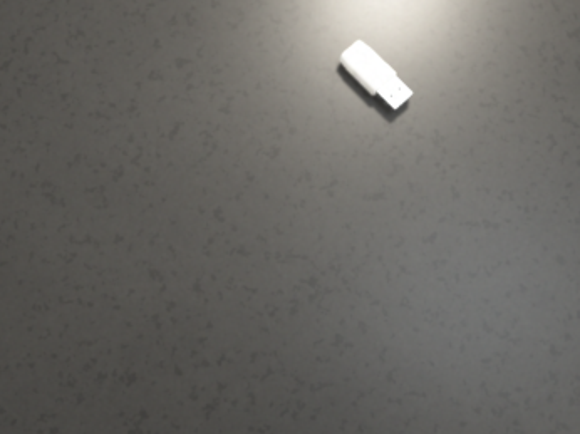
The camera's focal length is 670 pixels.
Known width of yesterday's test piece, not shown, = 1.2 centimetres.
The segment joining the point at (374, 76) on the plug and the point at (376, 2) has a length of 4.5 centimetres.
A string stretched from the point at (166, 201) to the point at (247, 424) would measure 10.1 centimetres.
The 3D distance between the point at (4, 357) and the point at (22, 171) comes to 8.1 centimetres.
